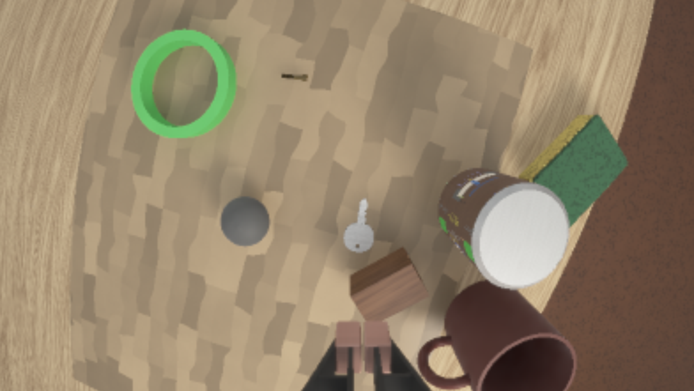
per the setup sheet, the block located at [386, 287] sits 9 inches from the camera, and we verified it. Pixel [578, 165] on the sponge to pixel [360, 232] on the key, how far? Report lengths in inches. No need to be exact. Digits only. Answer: 6
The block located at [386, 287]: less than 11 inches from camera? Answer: Yes
